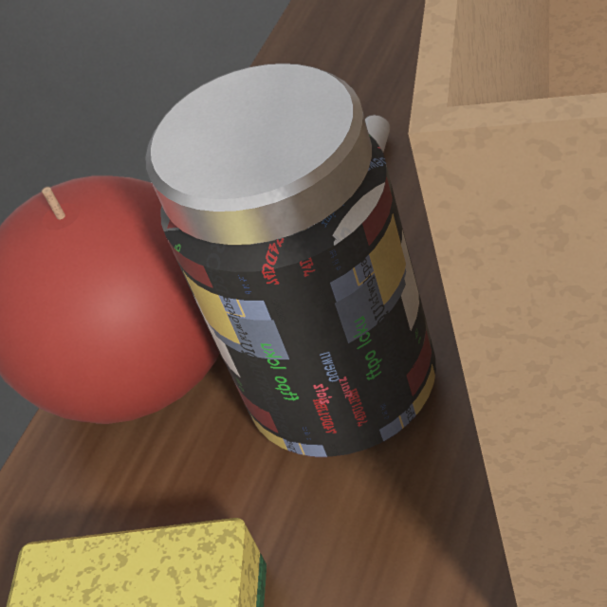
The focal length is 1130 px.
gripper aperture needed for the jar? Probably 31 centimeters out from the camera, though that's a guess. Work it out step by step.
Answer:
Depth: about 29.7 cm
Edge pixels: (191, 290), (403, 232)
Apparent size = sqrt((403 - 191)^2 + (290 - 232)^2) = 220 px
Physical size = depth * apparent size / focal length = 29.7 * 220 / 1130 = 5.8 cm
